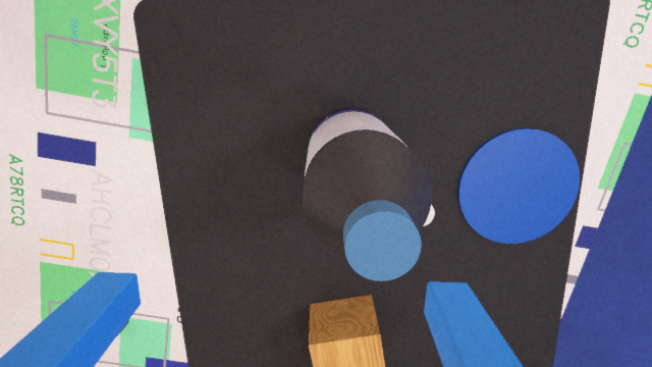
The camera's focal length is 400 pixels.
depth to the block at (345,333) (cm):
33
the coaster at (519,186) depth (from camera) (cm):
34
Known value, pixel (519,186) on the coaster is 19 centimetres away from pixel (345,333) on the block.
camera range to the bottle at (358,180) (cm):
18
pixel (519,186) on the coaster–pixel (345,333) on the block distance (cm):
19
